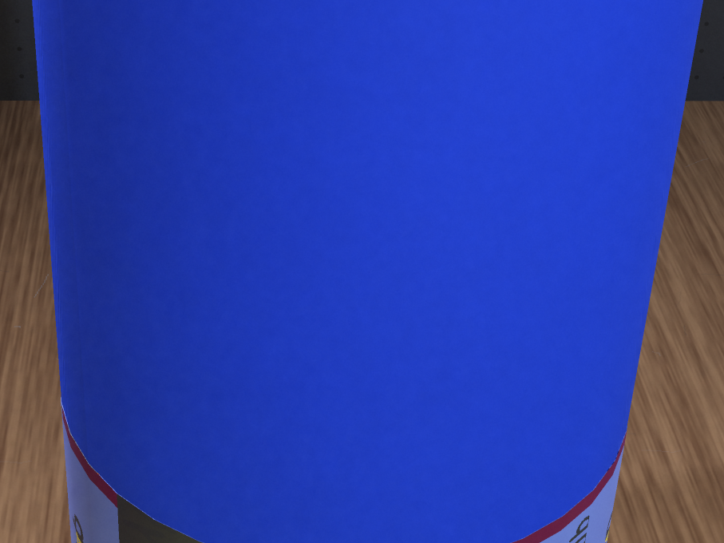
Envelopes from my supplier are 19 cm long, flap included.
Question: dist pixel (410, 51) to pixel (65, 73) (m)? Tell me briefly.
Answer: approx 0.047 metres

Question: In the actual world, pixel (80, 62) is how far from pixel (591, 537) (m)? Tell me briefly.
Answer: Straight line: 0.104 metres.

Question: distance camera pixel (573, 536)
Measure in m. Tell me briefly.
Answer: 0.223 metres or so.

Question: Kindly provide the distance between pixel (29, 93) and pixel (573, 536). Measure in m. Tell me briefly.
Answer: Just about 0.467 metres.

